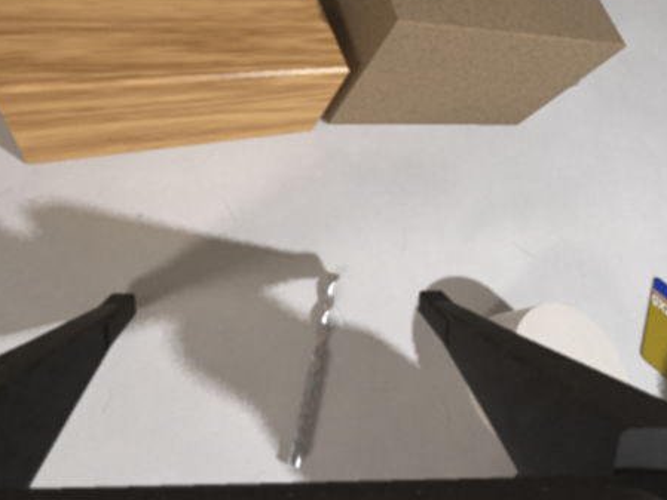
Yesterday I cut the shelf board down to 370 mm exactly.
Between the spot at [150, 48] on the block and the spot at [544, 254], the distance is 206 mm.
